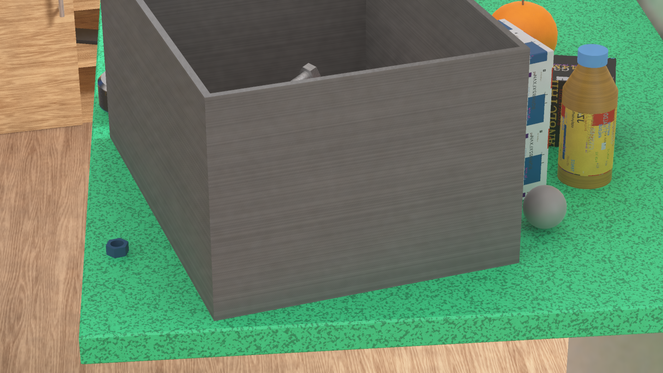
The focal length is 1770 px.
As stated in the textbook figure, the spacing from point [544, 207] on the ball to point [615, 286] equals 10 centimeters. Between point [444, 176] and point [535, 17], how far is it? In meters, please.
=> It comes to 0.42 meters.
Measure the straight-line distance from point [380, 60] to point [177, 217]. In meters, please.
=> I get 0.32 meters.
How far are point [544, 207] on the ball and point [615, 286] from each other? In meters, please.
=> It's 0.1 meters, as stated.
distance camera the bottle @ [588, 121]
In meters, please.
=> Depth: 1.52 meters.
